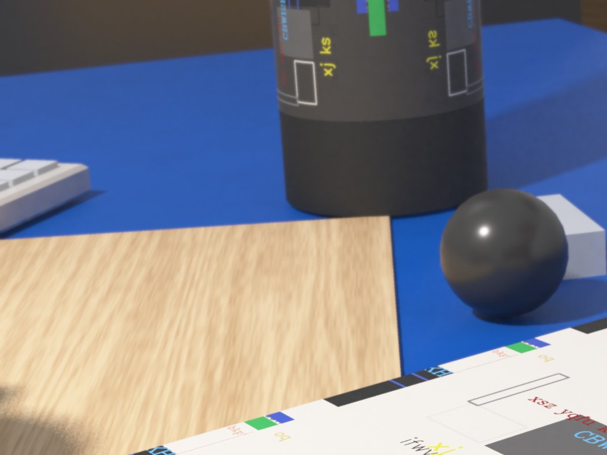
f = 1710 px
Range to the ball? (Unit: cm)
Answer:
54.8
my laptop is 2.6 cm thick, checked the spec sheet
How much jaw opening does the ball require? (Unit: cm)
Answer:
4.2
